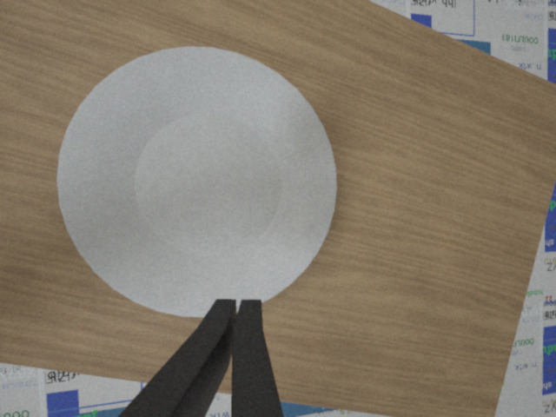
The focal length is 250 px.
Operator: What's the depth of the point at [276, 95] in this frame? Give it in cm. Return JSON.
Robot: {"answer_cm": 22.1}
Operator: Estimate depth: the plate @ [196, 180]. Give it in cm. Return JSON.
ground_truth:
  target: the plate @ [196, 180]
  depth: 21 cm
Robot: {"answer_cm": 21}
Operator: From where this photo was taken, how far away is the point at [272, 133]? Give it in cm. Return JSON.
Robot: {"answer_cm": 21.6}
